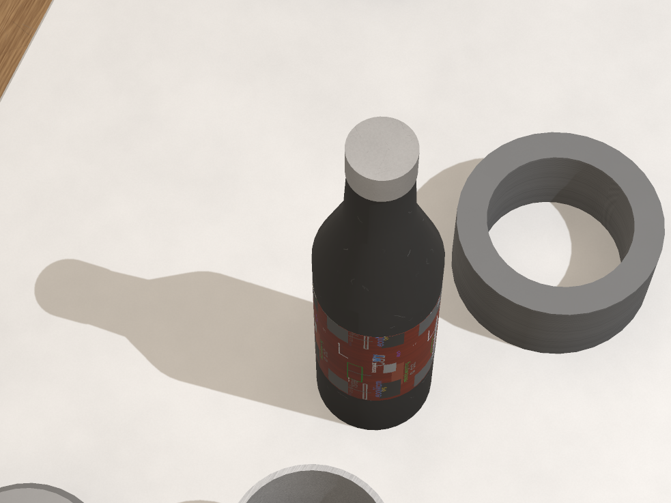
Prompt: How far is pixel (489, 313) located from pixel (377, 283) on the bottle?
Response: ~0.158 meters

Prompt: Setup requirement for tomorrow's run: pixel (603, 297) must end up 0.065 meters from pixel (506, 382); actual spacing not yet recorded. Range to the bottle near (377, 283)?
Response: ~0.722 meters

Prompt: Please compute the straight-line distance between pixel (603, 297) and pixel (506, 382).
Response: ~0.071 meters

